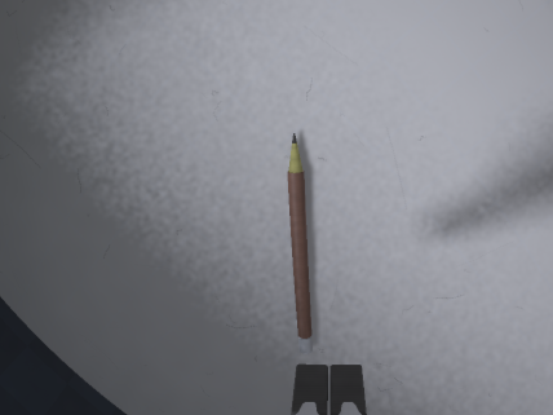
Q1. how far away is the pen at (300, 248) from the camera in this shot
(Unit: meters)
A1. 0.182 meters

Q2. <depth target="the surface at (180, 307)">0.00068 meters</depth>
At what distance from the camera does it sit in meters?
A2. That 0.00068 meters doesn't fit this picture. I'd estimate 0.213 meters.

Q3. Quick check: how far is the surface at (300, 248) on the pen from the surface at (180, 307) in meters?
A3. 0.086 meters

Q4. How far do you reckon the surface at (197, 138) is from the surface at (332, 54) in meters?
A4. 0.076 meters

